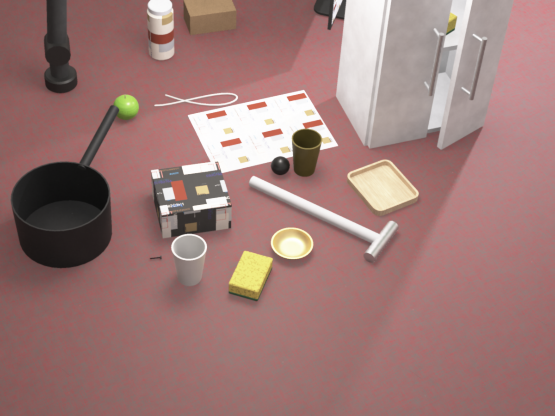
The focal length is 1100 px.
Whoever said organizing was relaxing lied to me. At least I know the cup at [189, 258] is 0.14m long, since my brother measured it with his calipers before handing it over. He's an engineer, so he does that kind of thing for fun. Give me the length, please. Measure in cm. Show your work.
True size = 14.0 cm (from the question)
No estimate is needed, so the answer is 14.0 cm.
